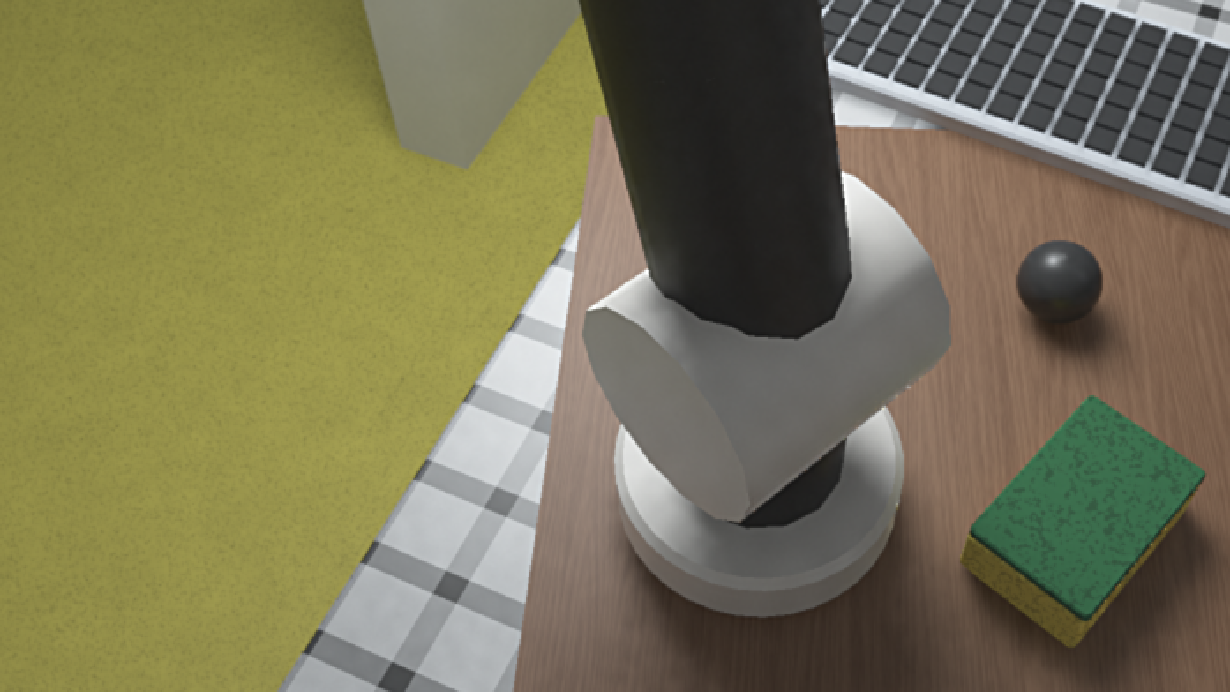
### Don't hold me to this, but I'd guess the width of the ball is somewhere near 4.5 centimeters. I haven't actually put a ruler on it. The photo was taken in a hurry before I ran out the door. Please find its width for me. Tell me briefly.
In reality, the ball is 4.1 centimeters wide.

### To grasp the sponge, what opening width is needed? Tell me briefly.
The true width of the sponge is 6.4 centimeters.

